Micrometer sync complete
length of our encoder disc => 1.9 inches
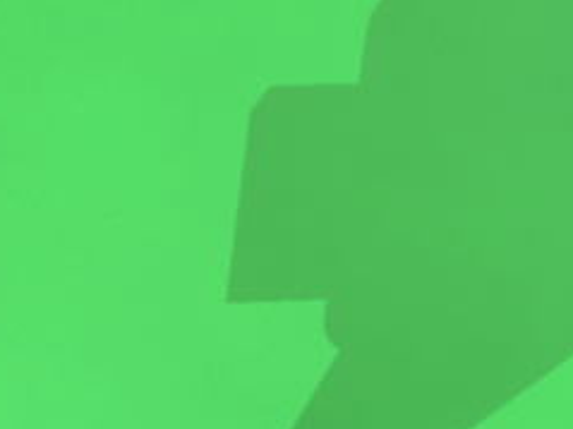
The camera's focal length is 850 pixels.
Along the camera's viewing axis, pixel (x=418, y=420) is 5.3 inches out.
